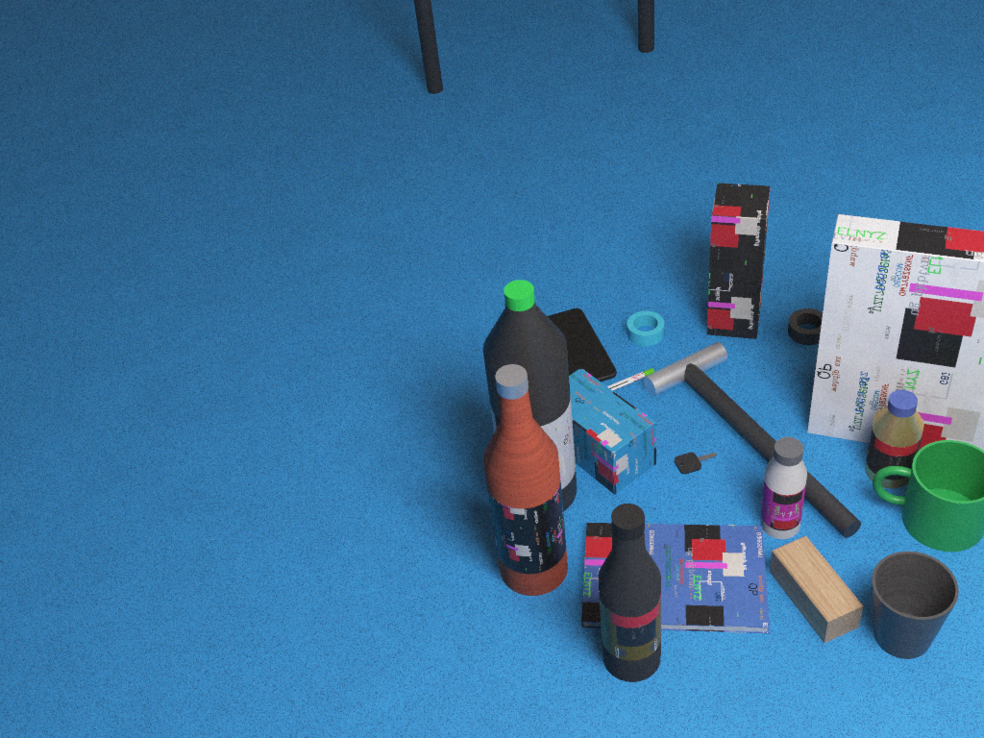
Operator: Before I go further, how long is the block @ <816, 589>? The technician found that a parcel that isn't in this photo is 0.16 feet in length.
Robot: 0.4 feet
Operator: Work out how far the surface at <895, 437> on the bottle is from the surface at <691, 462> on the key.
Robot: 0.8 feet
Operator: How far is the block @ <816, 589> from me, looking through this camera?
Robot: 4.1 feet
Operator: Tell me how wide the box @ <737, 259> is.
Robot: 0.2 feet
